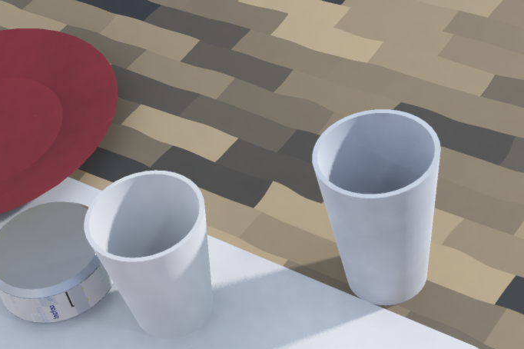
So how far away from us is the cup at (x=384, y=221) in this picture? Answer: 61.1 cm
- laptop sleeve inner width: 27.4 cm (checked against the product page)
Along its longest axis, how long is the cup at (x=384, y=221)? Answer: 12 cm
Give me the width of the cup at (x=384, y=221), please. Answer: 6.3 cm
